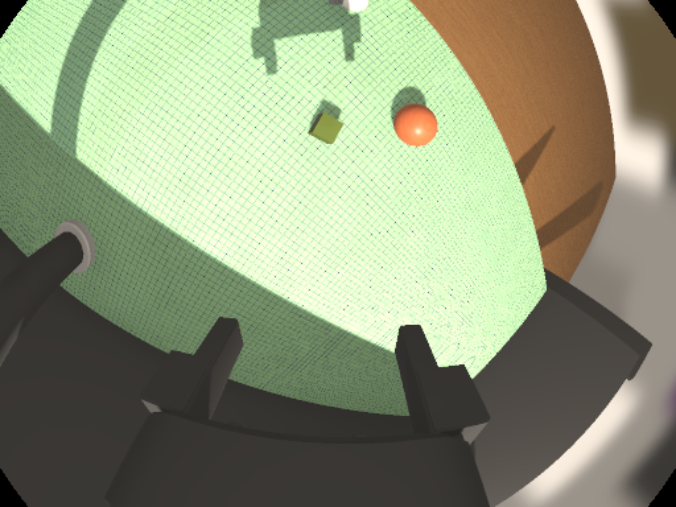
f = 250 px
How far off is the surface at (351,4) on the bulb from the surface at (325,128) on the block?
around 202 millimetres
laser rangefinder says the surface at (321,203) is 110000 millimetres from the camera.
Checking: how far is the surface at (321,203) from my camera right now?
That 110000 millimetres doesn't fit this picture. I'd estimate 369 millimetres.
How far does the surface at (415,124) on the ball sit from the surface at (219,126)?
around 263 millimetres
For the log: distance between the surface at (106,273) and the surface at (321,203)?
around 389 millimetres
